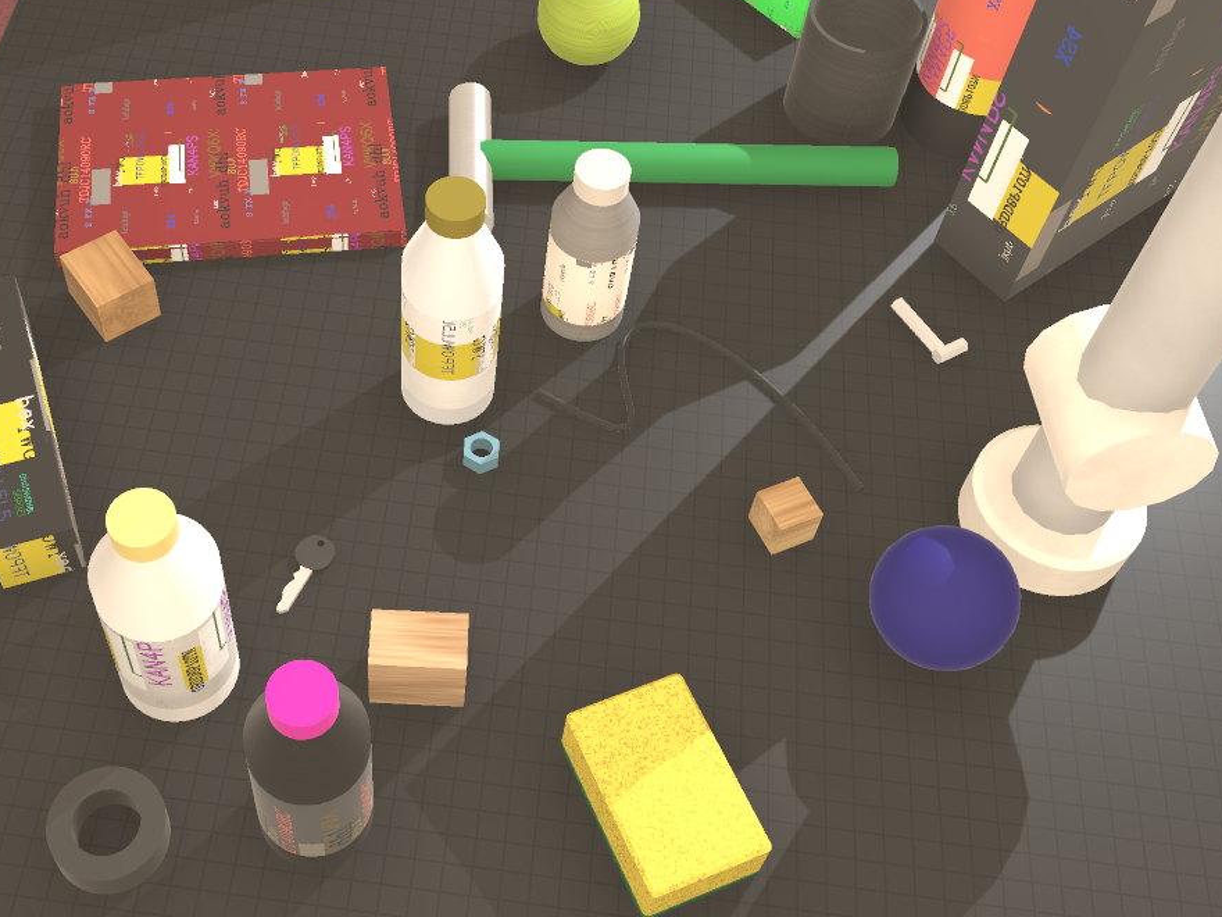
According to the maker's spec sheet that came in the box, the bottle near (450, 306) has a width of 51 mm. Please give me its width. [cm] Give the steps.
Real span = 5.1 cm (your figure)
No estimate is needed, so the answer is 5.1 cm.
